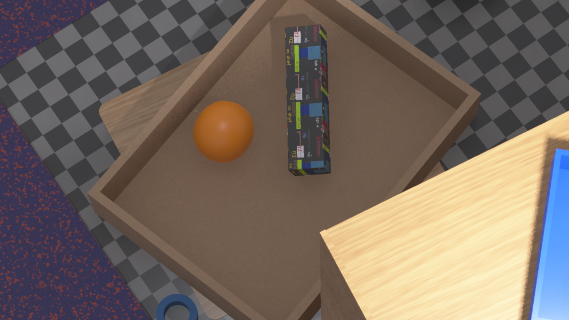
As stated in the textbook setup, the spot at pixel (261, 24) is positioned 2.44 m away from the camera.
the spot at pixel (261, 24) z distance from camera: 2.44 m
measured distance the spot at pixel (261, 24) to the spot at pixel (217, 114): 0.17 m
